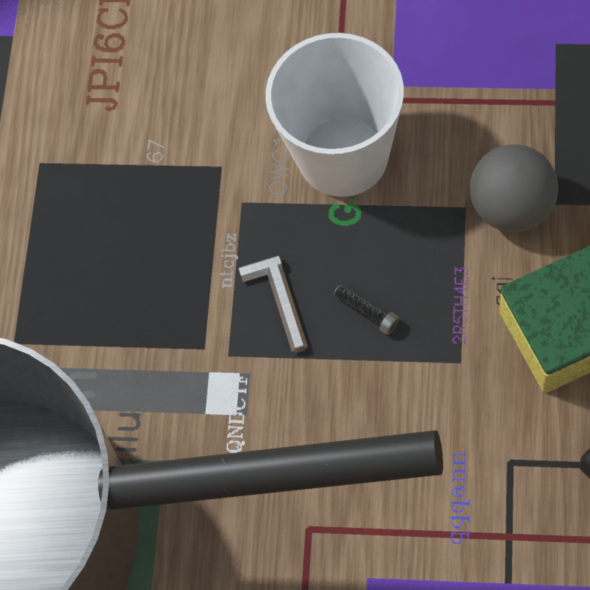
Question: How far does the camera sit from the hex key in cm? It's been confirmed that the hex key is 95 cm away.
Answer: 95 centimeters

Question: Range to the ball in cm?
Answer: roughly 92.4 centimeters

